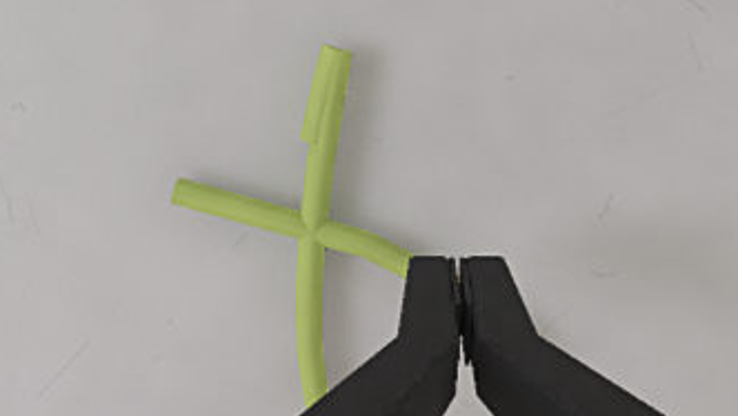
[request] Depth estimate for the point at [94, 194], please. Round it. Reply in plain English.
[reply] Along the camera's viewing axis, the point at [94, 194] is 17 centimeters out.
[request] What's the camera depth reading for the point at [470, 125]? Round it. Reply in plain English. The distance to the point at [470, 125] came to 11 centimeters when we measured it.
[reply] The point at [470, 125] is at a depth of 11 centimeters.
